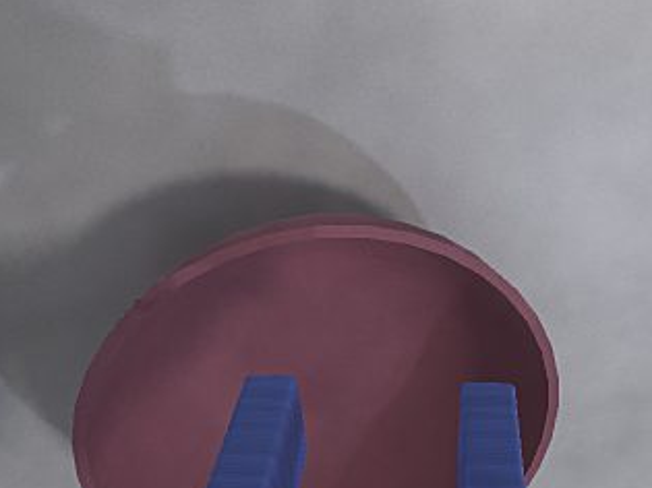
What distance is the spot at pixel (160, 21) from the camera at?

16.6 centimeters, roughly.

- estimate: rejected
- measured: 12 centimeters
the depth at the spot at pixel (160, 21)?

That's 12 centimeters.

